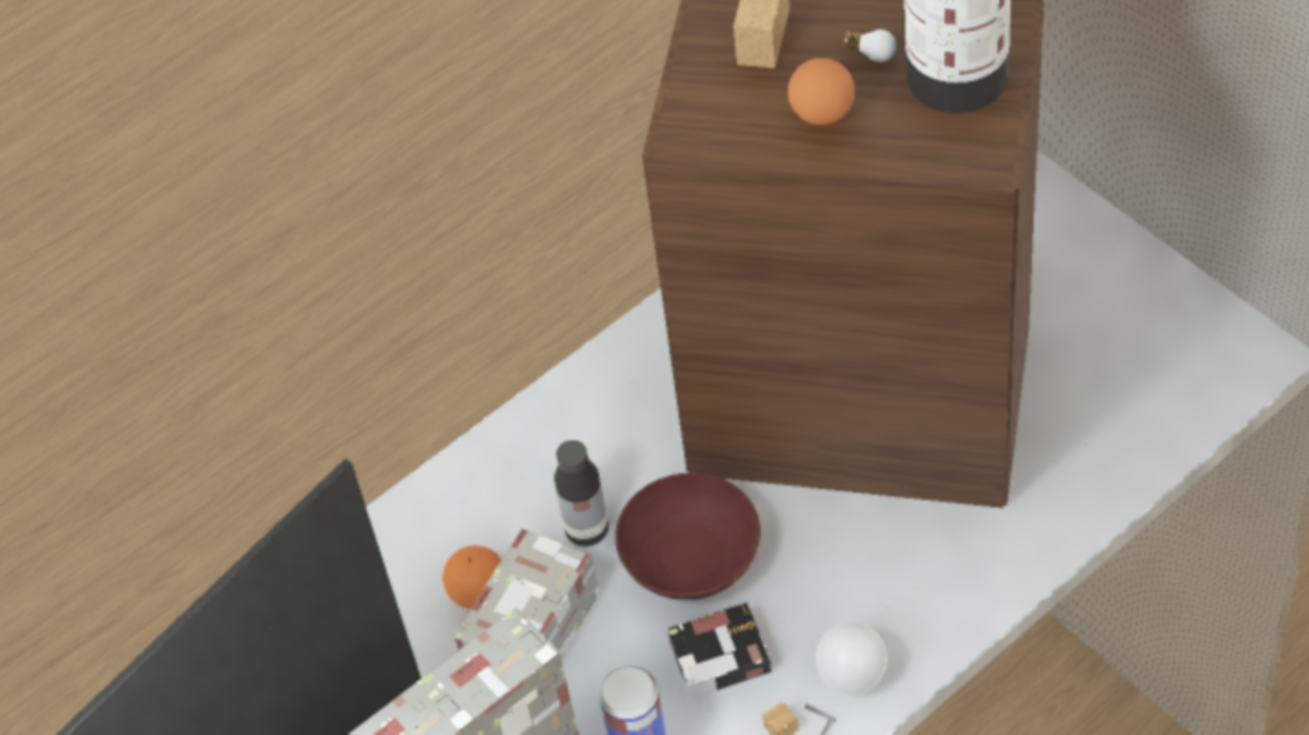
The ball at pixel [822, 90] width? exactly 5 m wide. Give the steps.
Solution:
5 m can't be right, so I'll go by the picture.
Depth ≈ 216.1 cm
Endpoints: (789, 91), (853, 91)
Apparent span = 853 − 789 = 64 px
Focal length ≈ 2560 px
Actual span = depth × apparent span / focal length = 216.1 × 64 / 2560 = 5.4 cm
